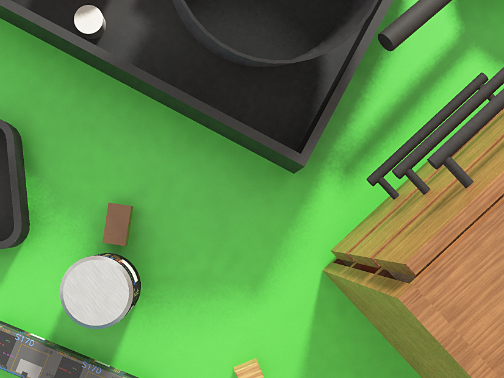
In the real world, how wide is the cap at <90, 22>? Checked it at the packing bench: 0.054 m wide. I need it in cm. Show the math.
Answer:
True size = 5.4 cm (your figure)
No estimate is needed, so the answer is 5.4 cm.
